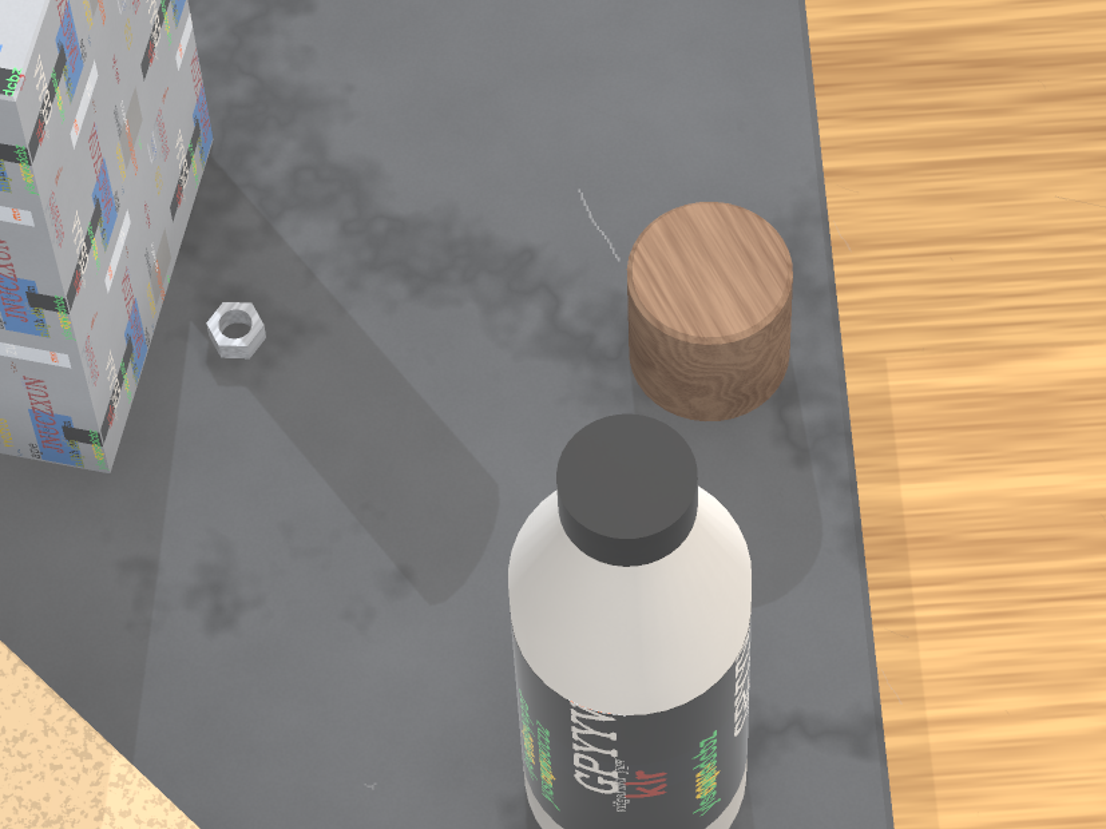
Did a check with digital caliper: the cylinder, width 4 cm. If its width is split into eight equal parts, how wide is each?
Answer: 0.5 cm.
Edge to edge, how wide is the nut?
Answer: 1.4 cm.
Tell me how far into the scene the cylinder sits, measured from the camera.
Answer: 105.6 cm.
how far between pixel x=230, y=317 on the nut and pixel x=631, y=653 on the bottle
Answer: 21.4 cm.
